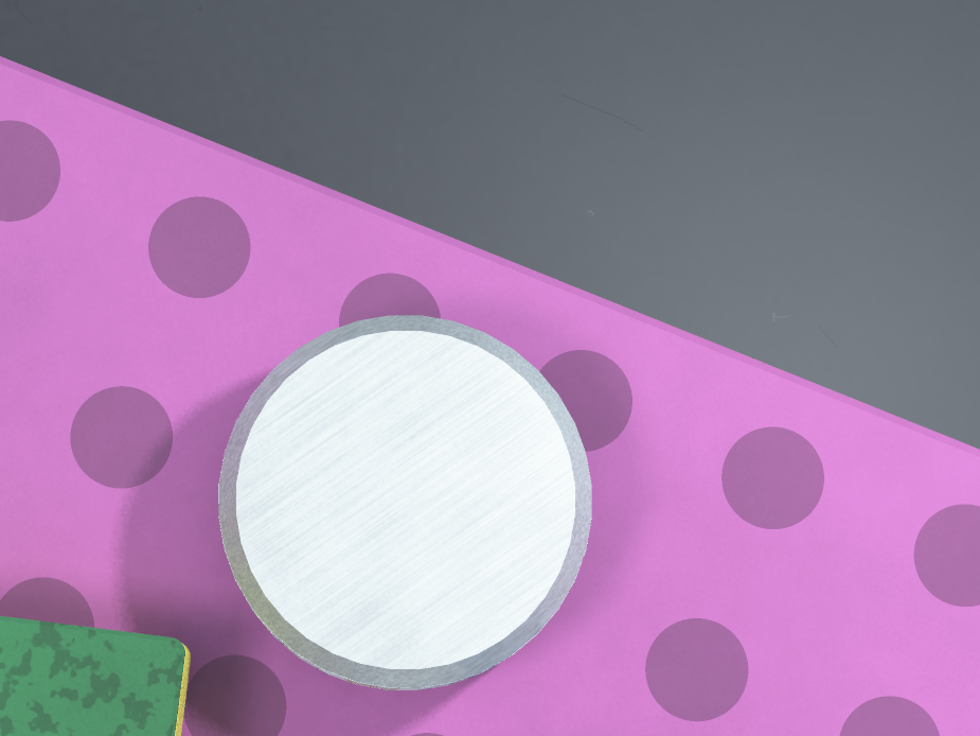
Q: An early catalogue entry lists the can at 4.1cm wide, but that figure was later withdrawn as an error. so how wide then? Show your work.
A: Depth ≈ 87.0 cm
Edge pixels: (244, 593), (566, 409)
Apparent size = √((566 - 244)² + (593 - 409)²) = 371 px
Focal length ≈ 3840 px
Physical size = depth × apparent size / focal length = 87.0 × 371 / 3840 = 8.4 cm
